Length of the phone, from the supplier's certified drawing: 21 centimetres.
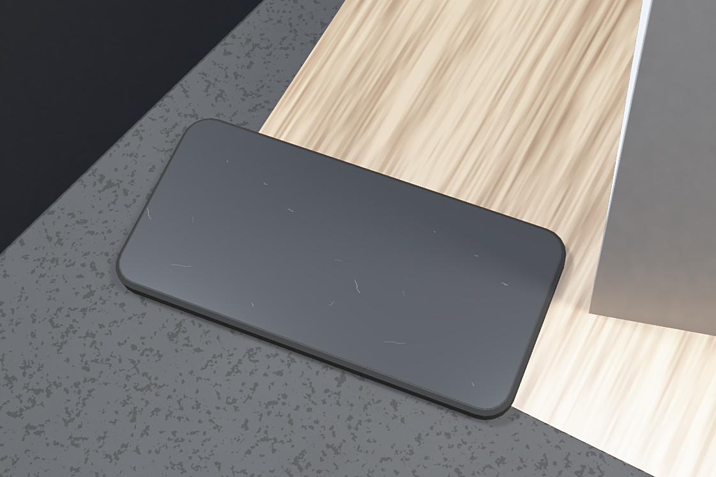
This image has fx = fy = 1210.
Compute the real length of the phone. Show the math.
Actual size: about 21.0 cm, as given
No estimate is needed, so the answer is 21.0 cm.
